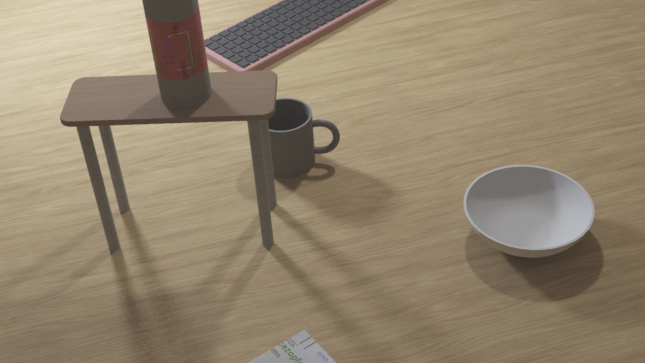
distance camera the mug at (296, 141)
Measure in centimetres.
126.3
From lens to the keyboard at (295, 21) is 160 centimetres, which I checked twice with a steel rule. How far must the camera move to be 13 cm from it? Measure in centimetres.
147
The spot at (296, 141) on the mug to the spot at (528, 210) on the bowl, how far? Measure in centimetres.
31.9
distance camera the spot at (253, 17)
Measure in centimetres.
162
